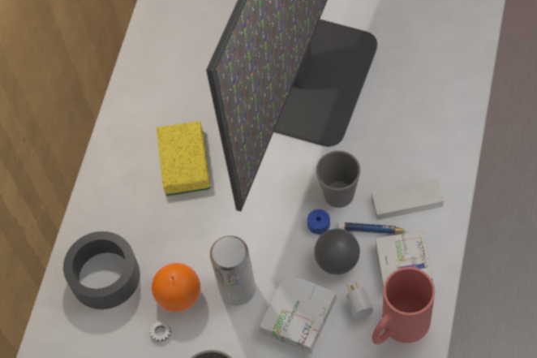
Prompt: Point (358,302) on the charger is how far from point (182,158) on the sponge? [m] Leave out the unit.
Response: 0.35

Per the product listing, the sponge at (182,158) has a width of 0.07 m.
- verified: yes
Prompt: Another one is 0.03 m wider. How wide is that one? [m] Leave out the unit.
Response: 0.1

